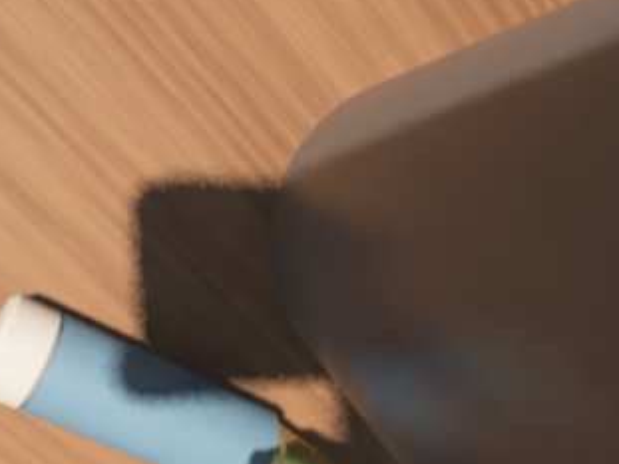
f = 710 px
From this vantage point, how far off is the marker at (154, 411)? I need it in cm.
roughly 11.4 cm

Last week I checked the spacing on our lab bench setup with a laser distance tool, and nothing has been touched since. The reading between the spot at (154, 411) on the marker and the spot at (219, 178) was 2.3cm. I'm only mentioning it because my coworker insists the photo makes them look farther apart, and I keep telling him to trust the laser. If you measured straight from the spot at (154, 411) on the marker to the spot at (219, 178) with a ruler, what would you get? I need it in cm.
2.3 cm

